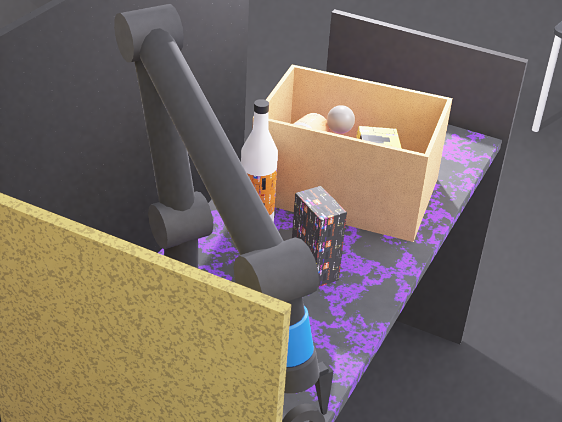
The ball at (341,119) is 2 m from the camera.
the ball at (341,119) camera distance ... 2 m
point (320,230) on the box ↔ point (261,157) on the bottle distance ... 0.2 m
